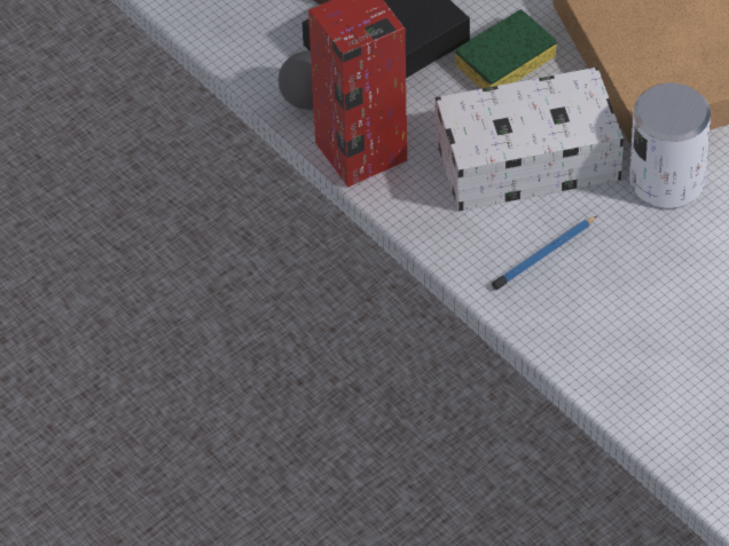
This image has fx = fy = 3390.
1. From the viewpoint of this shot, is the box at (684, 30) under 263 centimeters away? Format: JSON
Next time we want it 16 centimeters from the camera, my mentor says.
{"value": false}
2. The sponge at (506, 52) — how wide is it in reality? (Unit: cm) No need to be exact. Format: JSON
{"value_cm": 6}
